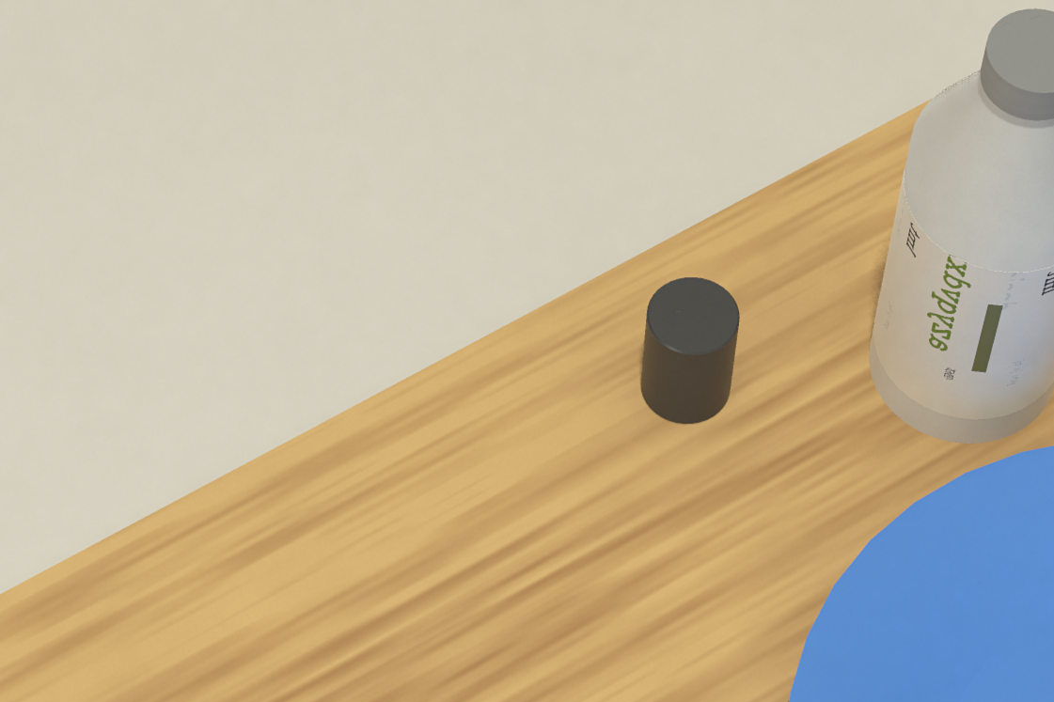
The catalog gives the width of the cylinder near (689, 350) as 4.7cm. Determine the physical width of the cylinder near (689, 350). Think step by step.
True span ~ 4.7 cm (from the question)
So the width is 4.7 cm.
